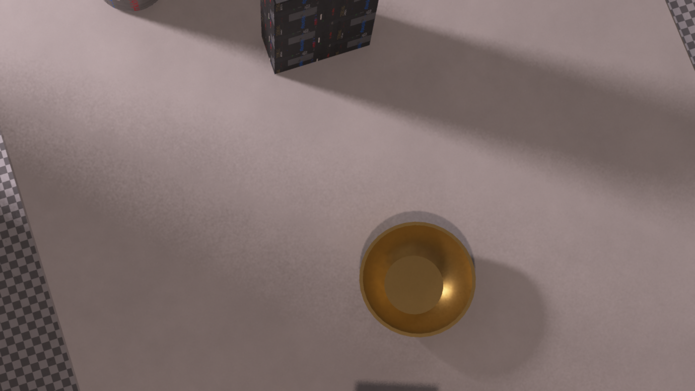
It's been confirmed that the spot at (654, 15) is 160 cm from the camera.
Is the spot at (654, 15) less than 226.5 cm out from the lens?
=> Yes.
